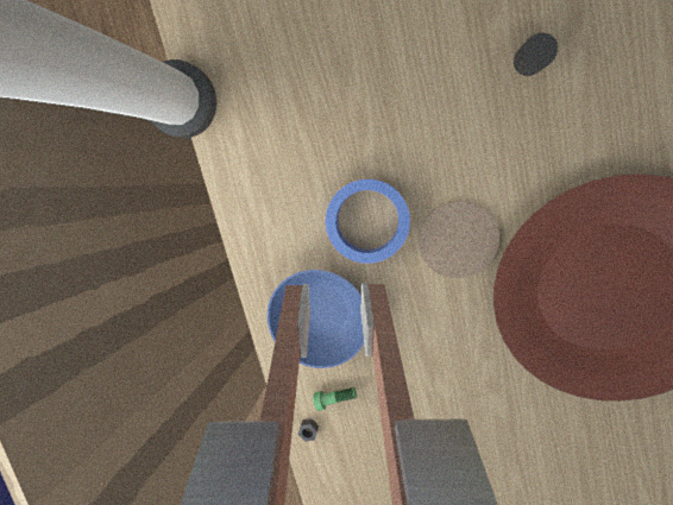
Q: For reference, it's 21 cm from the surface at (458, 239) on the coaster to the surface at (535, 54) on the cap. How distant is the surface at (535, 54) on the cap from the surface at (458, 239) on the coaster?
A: 21 cm.
